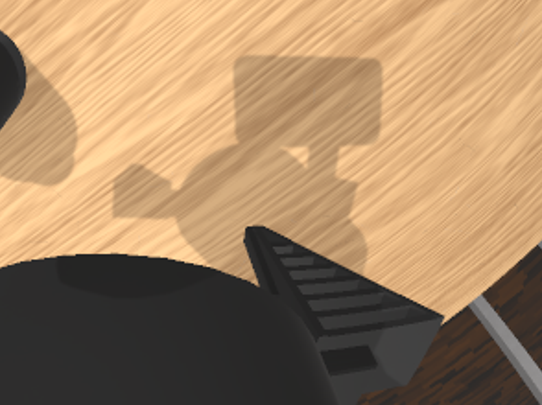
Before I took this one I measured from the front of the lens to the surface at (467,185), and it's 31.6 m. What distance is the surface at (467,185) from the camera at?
31.6 m can't be right. It looks like about 31.6 cm.

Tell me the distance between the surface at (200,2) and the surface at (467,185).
21.7 cm

